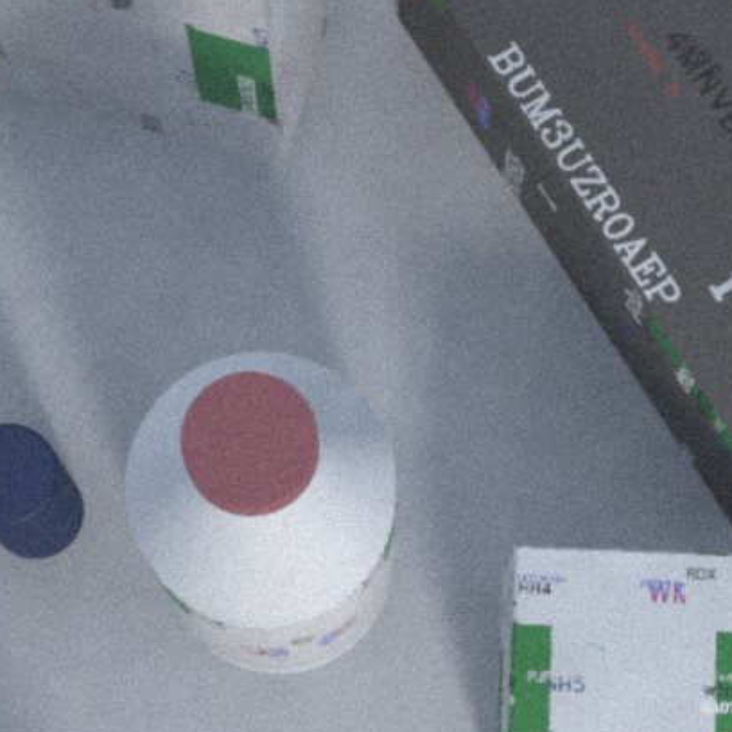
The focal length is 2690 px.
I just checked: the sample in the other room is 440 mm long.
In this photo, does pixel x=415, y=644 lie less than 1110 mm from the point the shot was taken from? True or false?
true
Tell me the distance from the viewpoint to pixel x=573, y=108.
729 mm
